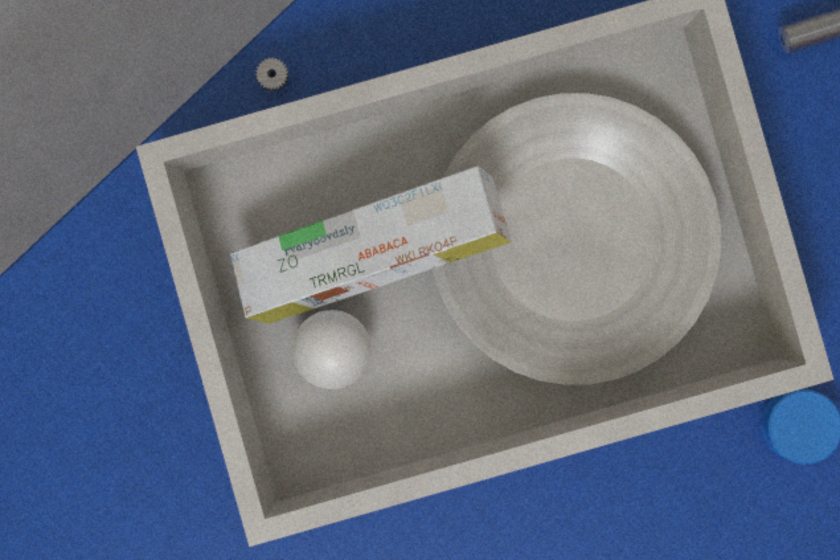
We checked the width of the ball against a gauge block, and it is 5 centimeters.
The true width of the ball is 5 centimeters.
